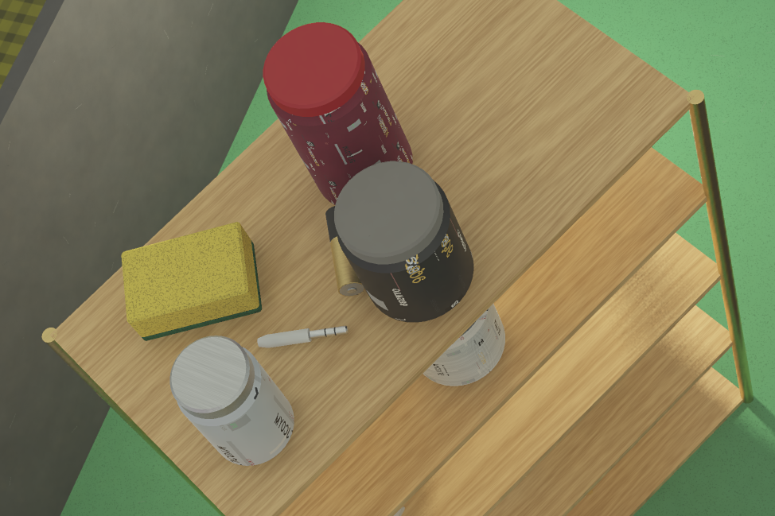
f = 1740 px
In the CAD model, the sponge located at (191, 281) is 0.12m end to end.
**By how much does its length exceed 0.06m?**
0.06m

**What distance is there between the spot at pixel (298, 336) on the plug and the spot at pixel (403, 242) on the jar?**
~0.17m

